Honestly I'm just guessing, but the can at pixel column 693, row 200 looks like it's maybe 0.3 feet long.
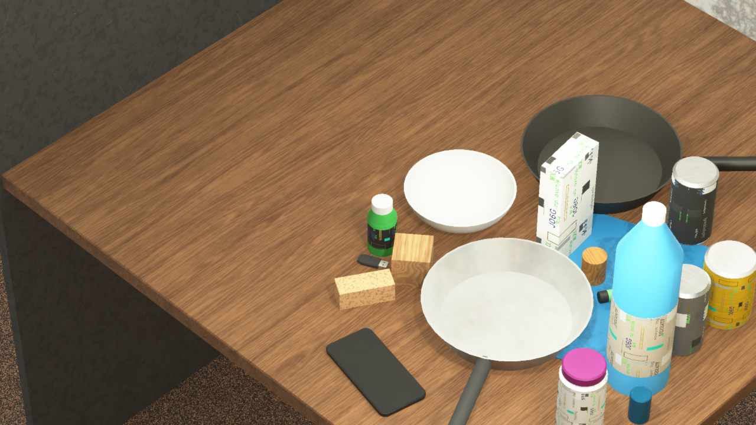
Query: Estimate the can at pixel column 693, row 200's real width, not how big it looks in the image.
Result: 0.2 feet.
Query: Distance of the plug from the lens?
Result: 11.3 feet.
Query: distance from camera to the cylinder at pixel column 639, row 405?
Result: 10.5 feet.
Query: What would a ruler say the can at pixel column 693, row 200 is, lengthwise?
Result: 0.4 feet.
